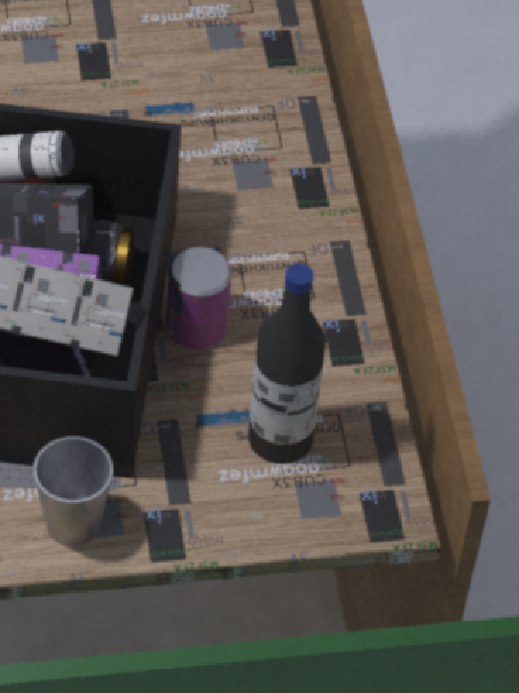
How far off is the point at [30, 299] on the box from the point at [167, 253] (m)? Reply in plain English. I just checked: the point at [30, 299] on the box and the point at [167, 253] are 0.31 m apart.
0.31 m

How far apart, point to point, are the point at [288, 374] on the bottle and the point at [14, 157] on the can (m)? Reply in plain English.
0.44 m

